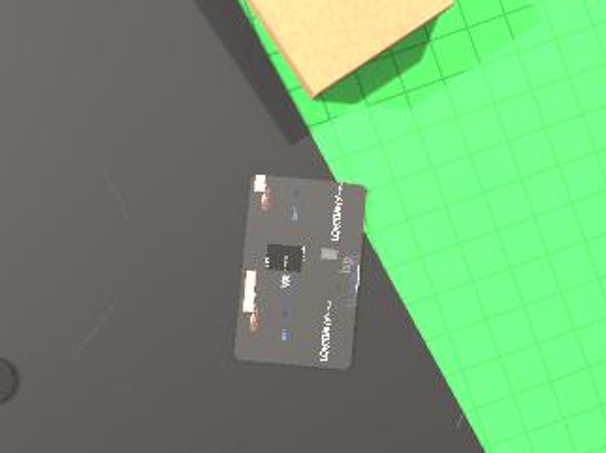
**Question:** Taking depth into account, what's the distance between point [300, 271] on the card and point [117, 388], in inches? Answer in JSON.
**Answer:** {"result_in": 3.9}

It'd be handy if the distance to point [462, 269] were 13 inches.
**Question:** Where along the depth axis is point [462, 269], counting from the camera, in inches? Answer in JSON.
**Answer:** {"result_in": 13.9}

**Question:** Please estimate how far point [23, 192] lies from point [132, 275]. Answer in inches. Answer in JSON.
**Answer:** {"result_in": 2.5}

